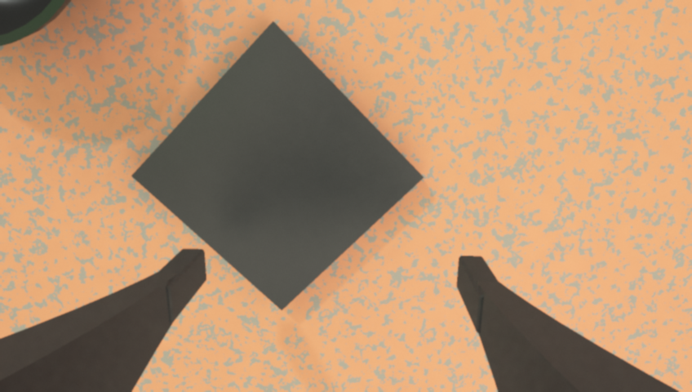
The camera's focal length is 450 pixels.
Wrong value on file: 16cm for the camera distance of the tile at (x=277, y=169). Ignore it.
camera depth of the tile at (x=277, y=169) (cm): 16.8
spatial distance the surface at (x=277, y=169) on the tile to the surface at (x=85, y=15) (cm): 8.9
